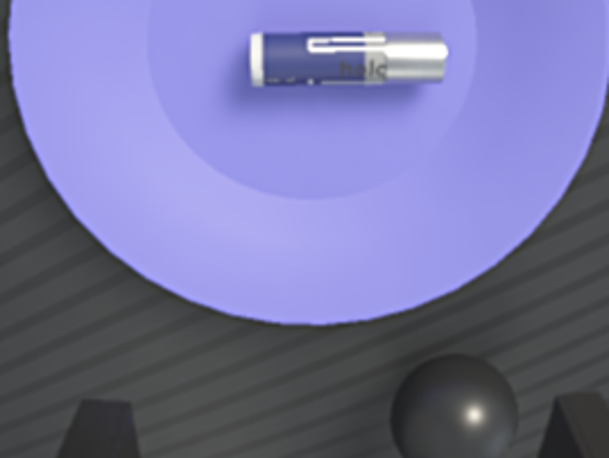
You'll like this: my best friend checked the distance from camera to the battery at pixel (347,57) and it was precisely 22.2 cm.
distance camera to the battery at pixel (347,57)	22.2 cm
